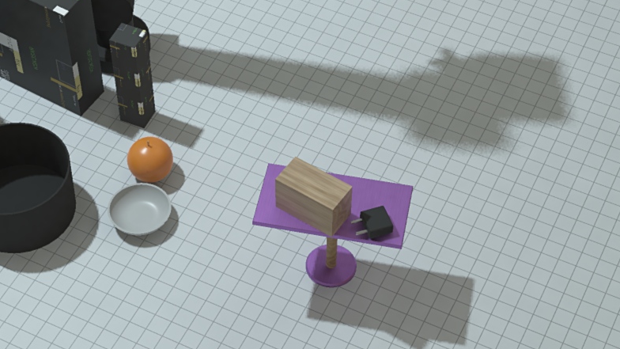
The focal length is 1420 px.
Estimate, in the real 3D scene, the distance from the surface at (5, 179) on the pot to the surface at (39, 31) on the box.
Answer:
around 0.23 meters
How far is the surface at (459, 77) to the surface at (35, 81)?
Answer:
around 0.67 meters
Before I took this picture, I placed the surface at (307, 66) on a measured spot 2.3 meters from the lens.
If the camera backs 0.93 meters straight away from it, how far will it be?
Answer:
3.23 meters
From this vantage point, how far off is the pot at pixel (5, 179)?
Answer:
around 2.14 meters
